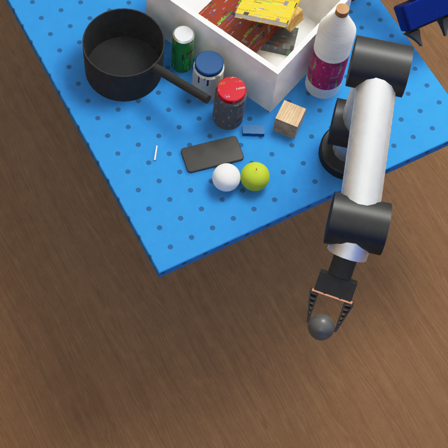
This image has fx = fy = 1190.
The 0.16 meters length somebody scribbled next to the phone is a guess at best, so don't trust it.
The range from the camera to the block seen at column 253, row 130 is 2.88 meters.
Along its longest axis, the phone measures 0.14 meters.
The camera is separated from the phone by 2.86 meters.
